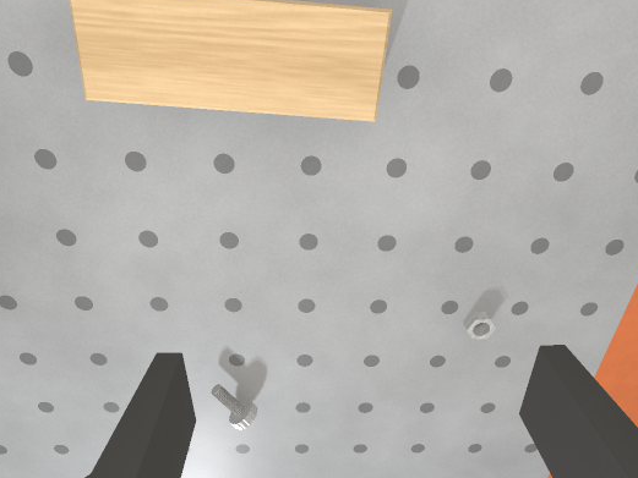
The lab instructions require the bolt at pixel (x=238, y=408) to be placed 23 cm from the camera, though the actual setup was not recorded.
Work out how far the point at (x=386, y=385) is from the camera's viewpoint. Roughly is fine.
About 19 cm.
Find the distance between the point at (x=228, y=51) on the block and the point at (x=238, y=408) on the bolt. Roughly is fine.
About 14 cm.
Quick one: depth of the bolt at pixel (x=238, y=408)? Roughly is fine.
About 18 cm.
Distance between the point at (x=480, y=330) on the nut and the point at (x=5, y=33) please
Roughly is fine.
About 18 cm.
